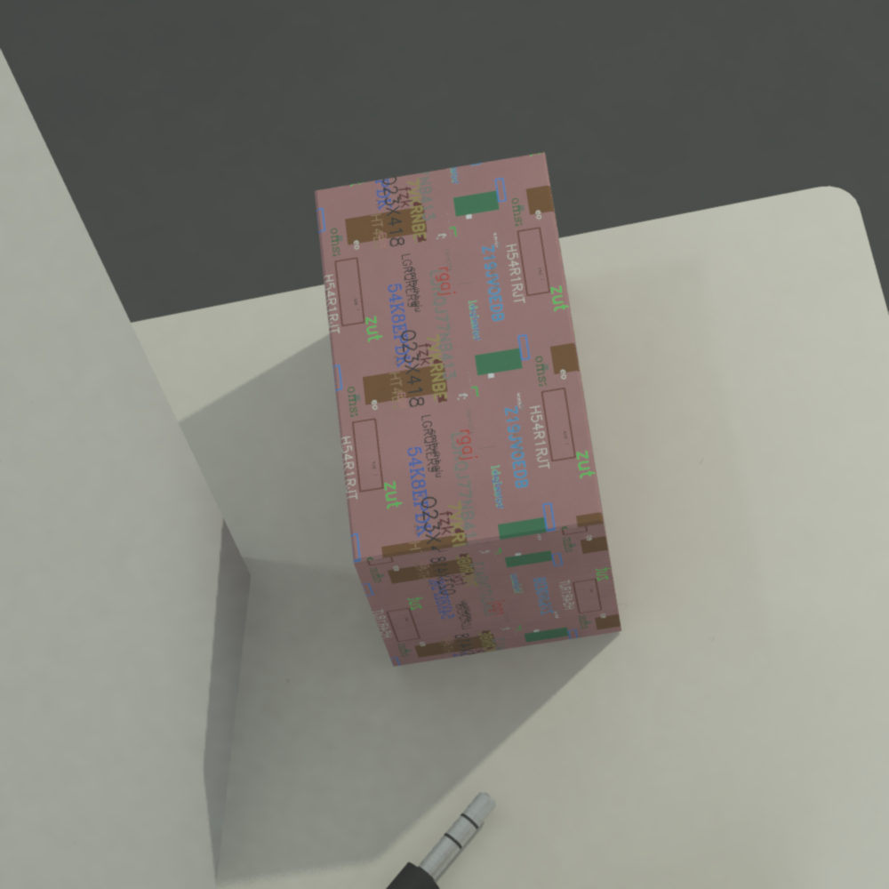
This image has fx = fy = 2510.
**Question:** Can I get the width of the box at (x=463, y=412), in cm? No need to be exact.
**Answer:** 7

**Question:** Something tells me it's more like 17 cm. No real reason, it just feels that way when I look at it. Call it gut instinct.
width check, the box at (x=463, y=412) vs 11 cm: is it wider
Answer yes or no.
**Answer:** no

